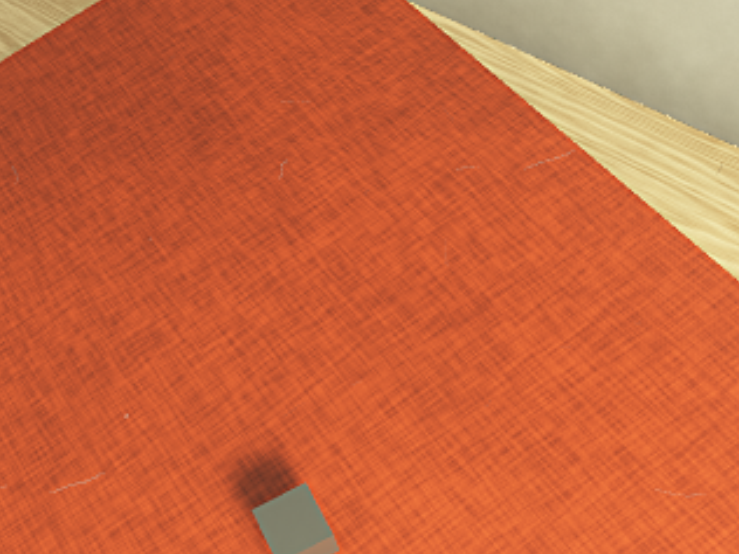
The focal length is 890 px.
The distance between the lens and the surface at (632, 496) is 0.34 m.
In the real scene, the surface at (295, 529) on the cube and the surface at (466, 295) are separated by 0.13 m, point to point.
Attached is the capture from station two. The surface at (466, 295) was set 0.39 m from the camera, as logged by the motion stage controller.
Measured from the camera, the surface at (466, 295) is 0.39 m away.
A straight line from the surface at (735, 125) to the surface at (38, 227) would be 0.58 m long.
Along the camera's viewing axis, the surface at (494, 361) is 0.37 m out.
